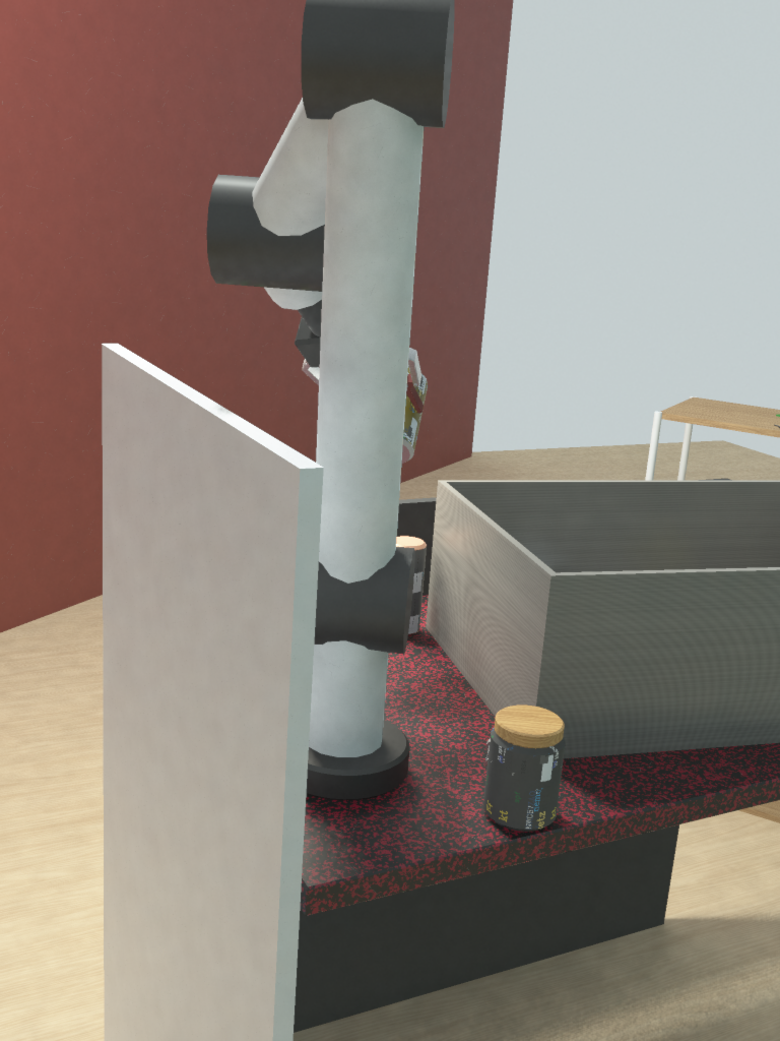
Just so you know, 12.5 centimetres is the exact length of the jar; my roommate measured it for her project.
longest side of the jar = 12.5 centimetres
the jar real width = 7.4 centimetres
